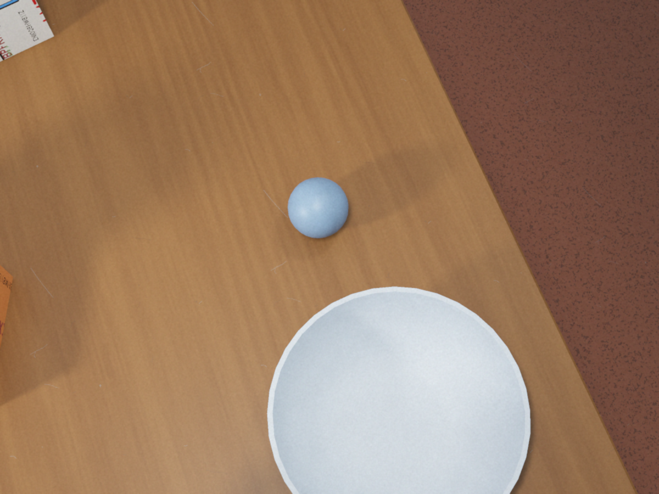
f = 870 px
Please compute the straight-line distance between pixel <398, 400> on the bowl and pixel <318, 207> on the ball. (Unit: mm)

131

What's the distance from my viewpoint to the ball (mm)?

549

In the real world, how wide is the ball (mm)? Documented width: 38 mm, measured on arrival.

38

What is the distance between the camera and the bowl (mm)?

536

